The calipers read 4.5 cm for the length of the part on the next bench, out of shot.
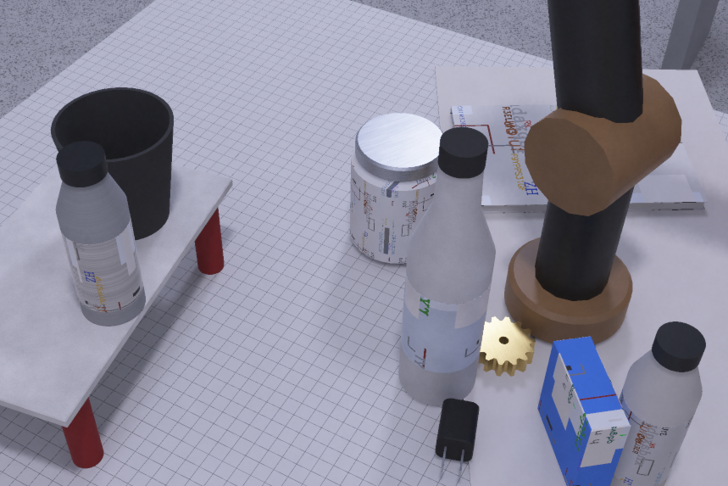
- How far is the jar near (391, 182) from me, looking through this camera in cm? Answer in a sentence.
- The scene depth at the jar near (391, 182) is 80.6 cm.
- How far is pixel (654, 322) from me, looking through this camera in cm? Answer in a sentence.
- The scene depth at pixel (654, 322) is 82.8 cm.
